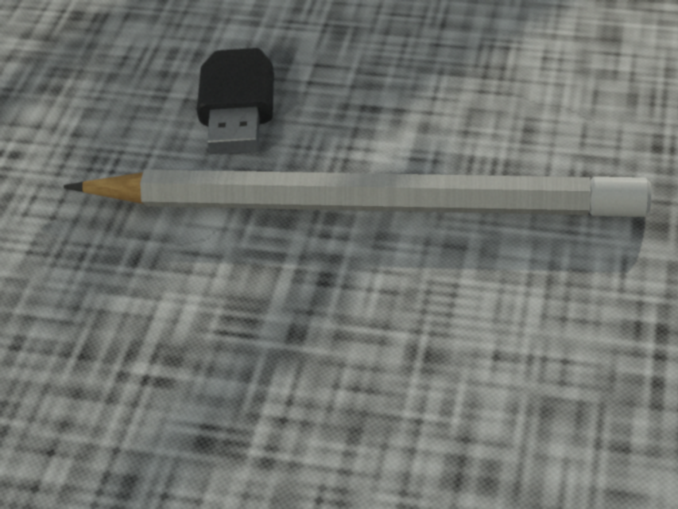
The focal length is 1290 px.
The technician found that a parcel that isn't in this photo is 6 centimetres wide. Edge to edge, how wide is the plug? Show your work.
Depth ≈ 32.2 cm
Edges: (197, 101), (273, 101)
Size in the image = 273 − 197 = 76 px
True size = depth × size in the image / focal length = 32.2 × 76 / 1290 = 1.9 cm
